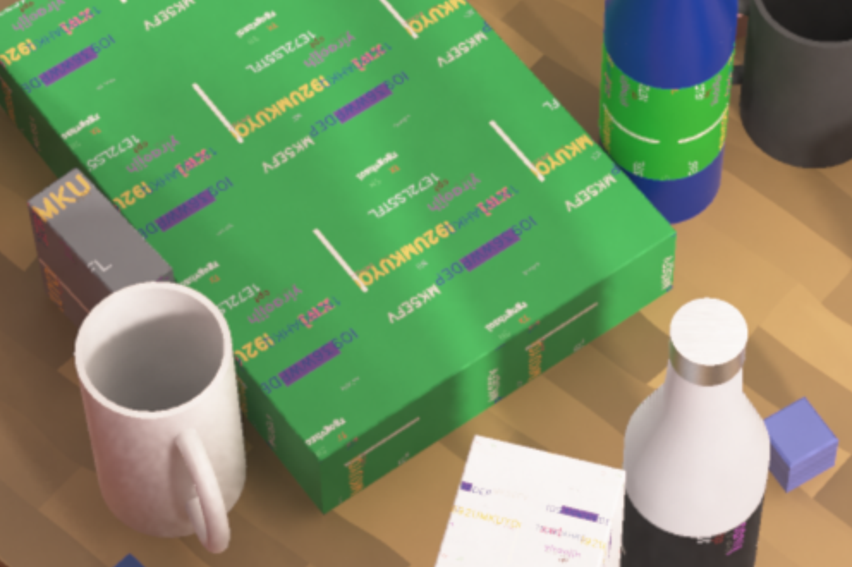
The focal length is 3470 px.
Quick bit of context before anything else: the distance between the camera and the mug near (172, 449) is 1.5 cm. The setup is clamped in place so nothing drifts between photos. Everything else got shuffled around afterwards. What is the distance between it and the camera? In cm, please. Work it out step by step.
1.5 cm can't be right, so I'll go by the picture.
Physical size ≈ 6.5 cm
Edge pixels: (89, 428), (237, 411)
Apparent size = √((237 − 89)² + (428 − 411)²) = 149 px
Depth = focal length × physical size / apparent size = 3470 × 6.5 / 149 = 151.4 cm
